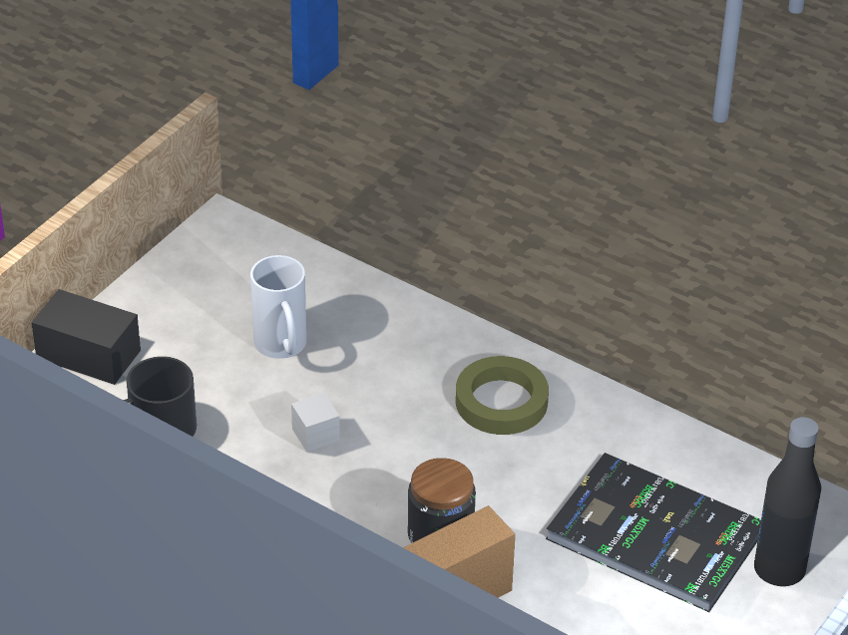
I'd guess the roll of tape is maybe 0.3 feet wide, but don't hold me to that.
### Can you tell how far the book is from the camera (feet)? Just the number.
9.3

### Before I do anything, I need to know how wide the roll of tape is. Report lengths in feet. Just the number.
0.4

